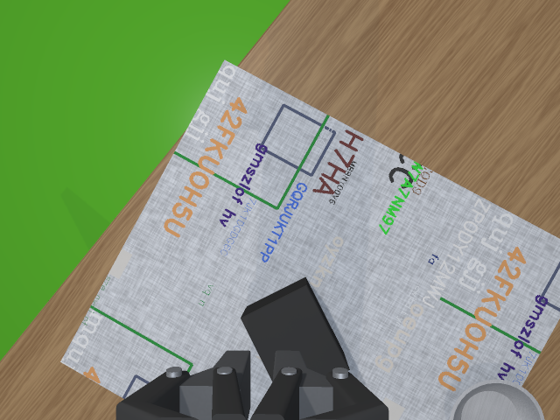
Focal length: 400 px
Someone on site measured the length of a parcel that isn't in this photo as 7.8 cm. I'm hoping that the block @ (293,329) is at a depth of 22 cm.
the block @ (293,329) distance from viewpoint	30.9 cm
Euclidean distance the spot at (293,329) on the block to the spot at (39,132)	124 cm
